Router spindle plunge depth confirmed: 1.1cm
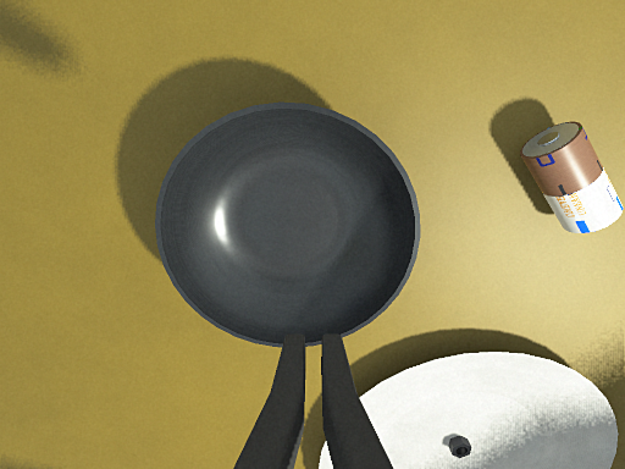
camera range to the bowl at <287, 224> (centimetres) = 24.6
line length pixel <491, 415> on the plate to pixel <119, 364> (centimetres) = 31.6
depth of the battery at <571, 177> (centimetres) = 20.7
